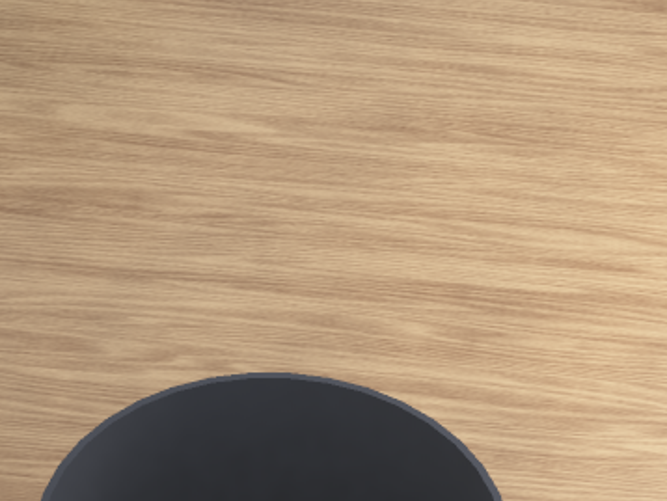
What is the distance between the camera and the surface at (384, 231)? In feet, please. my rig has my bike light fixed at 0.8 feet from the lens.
5
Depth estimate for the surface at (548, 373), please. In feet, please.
4.8
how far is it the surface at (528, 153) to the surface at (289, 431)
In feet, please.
0.9
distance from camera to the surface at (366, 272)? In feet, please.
5
